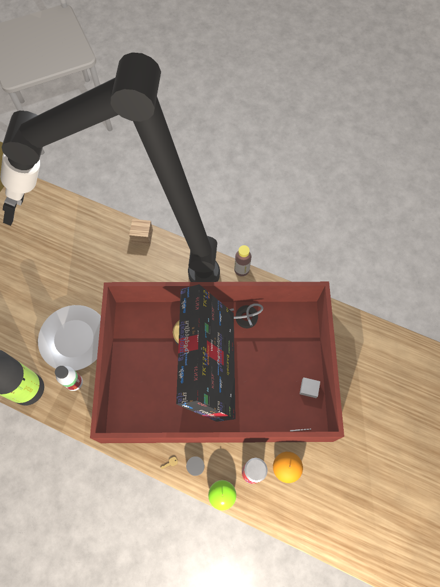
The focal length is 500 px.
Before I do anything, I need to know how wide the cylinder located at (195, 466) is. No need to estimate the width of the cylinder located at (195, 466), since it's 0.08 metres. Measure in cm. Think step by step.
Real size ≈ 8.0 cm (given)
No estimate is needed, so the answer is 8.0 cm.
